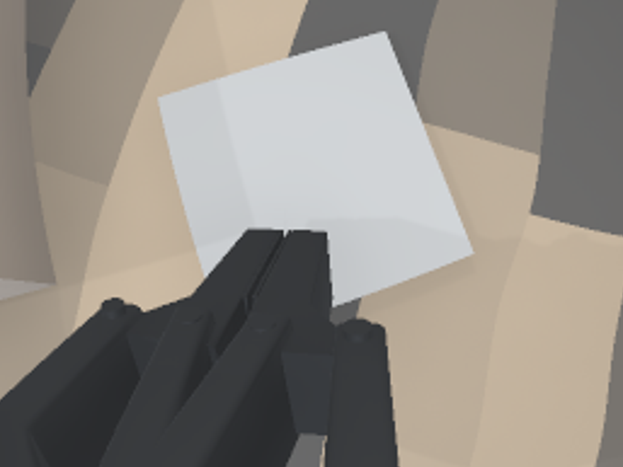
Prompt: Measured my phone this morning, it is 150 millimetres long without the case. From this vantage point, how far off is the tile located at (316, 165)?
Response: Looks like 139 millimetres.

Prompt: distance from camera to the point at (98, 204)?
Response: I'd estimate 141 millimetres.

